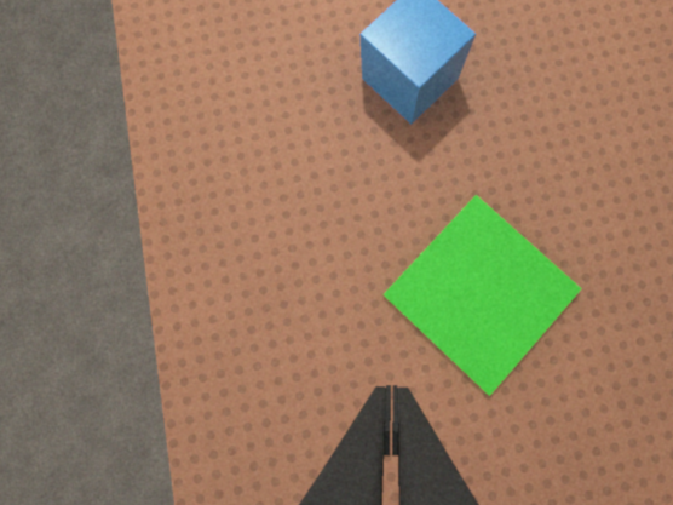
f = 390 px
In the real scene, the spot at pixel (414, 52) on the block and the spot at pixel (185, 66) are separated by 6.7 inches, point to point.
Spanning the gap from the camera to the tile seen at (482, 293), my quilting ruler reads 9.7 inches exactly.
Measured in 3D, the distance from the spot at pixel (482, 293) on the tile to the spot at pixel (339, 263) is 3.8 inches.
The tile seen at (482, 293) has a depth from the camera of 9.7 inches.
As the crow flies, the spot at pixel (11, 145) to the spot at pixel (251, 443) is 51.3 inches.
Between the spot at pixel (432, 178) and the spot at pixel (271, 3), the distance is 7.1 inches.
